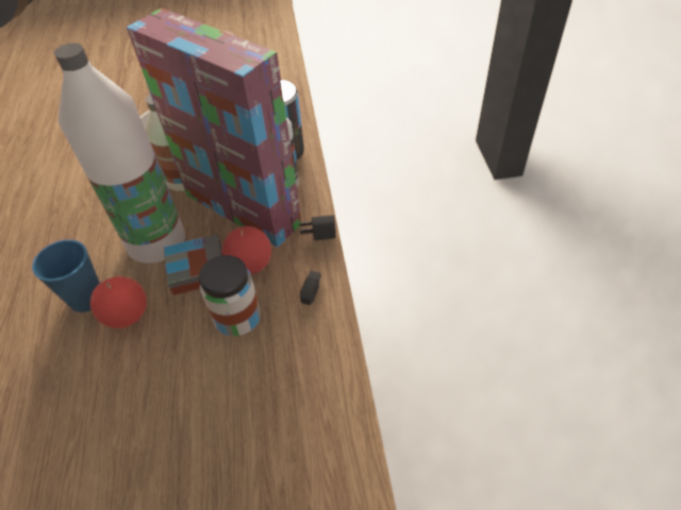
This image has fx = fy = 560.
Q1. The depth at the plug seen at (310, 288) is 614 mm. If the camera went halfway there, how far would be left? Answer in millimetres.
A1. 307

